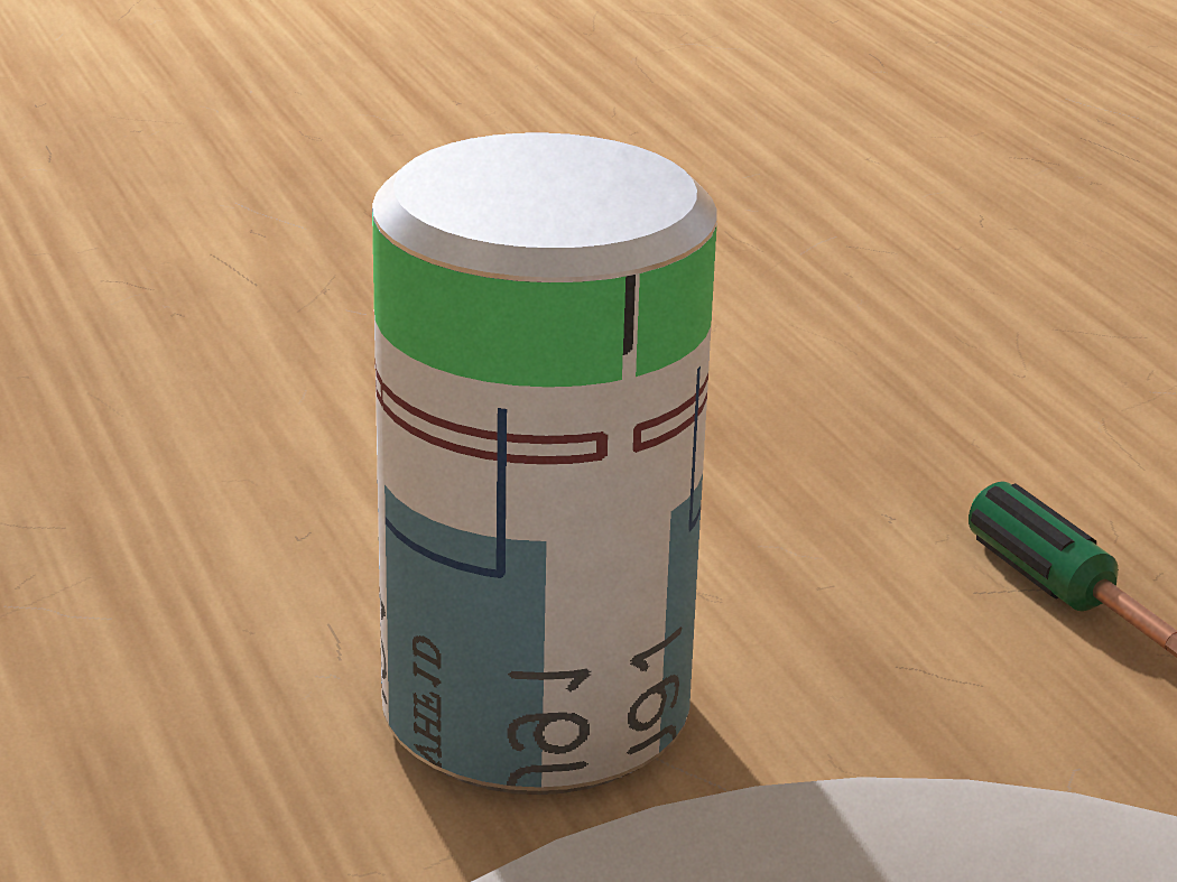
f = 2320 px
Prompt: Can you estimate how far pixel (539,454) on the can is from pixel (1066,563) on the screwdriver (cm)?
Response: 16.1 centimetres or so.

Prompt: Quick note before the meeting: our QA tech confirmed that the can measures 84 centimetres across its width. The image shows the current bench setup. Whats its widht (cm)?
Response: Roughly 6.4 centimetres. The 84 centimetres figure must have the wrong number or unit.

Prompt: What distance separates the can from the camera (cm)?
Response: It's 43.3 centimetres away.

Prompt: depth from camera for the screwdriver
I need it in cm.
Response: About 54.1 centimetres.

